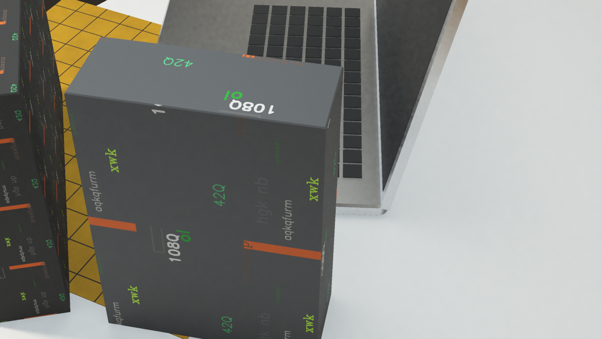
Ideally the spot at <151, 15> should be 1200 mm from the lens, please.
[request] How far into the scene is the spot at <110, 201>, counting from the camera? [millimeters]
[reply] 586 mm
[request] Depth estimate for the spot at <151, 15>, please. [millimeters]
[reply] 980 mm
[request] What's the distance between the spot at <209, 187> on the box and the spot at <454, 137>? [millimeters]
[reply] 339 mm
